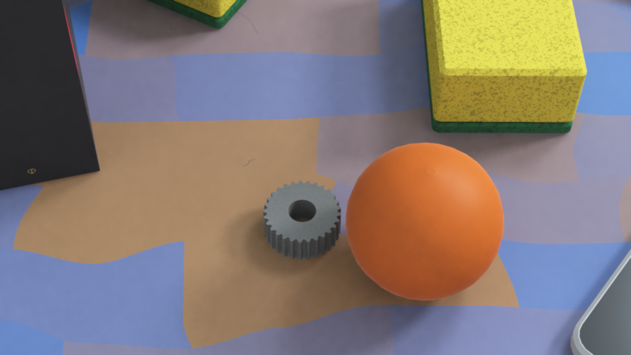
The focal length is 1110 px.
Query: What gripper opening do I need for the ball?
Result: 5.5 cm
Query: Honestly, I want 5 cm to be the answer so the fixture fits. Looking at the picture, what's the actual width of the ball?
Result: 5.5 cm
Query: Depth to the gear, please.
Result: 41.9 cm
